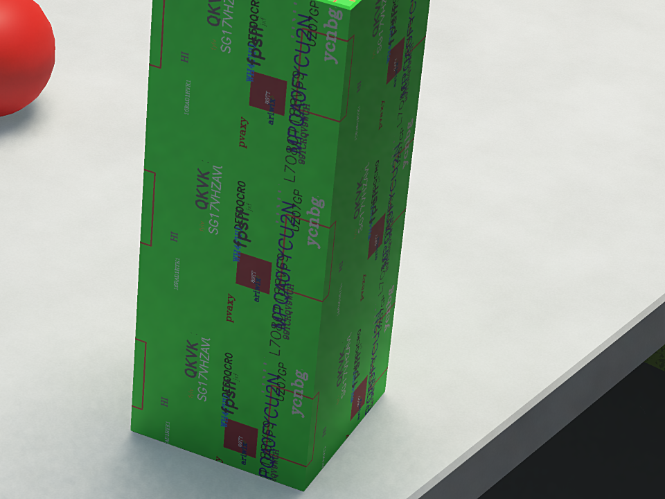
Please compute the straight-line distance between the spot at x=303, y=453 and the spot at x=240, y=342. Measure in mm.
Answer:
49mm.
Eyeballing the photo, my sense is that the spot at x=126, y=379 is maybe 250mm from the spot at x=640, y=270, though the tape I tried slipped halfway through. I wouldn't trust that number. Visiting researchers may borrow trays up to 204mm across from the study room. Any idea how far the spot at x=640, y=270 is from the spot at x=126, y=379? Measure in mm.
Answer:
240mm.
